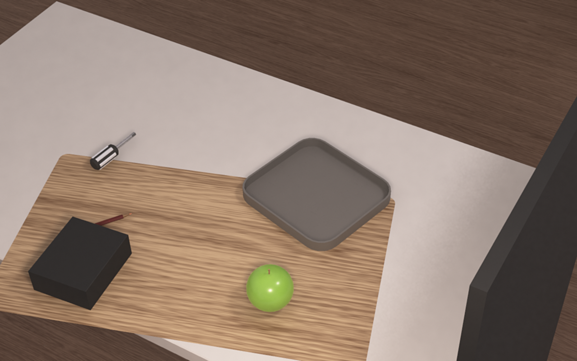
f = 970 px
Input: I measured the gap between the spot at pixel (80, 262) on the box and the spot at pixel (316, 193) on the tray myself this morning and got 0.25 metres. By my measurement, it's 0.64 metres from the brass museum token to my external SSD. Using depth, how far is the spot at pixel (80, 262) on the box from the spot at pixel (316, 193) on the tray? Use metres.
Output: 0.25 metres
